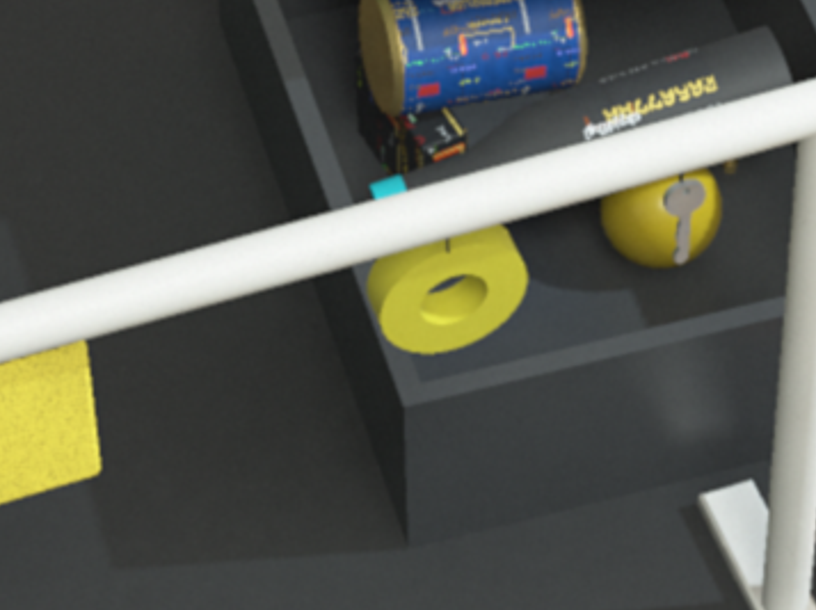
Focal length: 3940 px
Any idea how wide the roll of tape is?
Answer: In reality, the roll of tape is 0.07 m wide.
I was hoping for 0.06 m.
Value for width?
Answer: Measured across, the roll of tape comes to 0.07 m.
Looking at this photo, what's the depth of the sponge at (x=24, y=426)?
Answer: The depth of the sponge at (x=24, y=426) is 1.7 m.
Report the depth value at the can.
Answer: The z-distance from the camera to the can is 2.14 m.
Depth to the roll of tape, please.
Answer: The roll of tape has a depth from the camera of 1.77 m.
